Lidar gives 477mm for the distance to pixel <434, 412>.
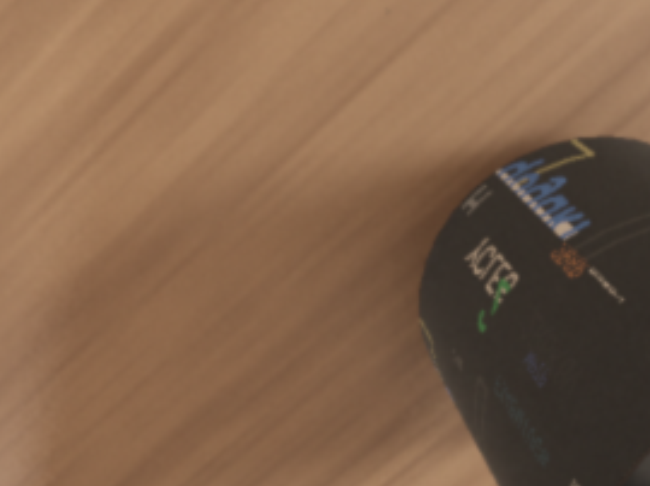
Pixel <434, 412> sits 477mm from the camera.
